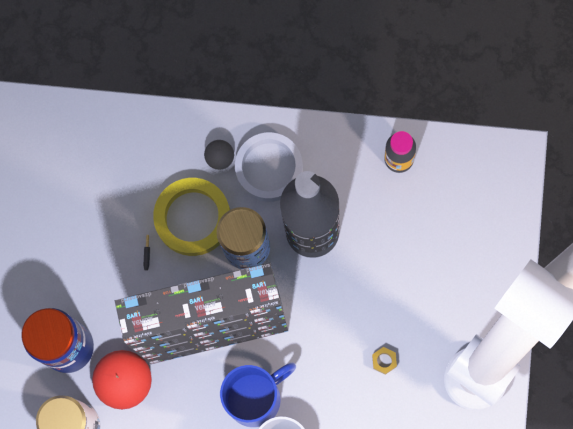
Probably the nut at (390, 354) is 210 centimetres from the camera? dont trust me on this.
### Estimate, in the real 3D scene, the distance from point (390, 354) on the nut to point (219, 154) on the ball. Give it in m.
0.37

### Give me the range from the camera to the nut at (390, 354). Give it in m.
1.98

